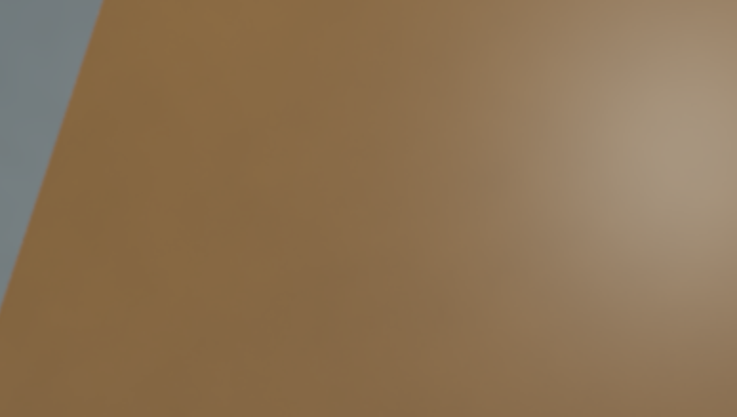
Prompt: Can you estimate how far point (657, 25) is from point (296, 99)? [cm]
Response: ~9.1 cm

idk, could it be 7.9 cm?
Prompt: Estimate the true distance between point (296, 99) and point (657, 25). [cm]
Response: approx 9.1 cm

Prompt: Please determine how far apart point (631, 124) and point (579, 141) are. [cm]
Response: They're about 1.2 cm apart.

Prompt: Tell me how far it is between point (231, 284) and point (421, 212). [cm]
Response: About 4.9 cm apart.

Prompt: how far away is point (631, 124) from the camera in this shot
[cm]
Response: That's 20.6 cm.

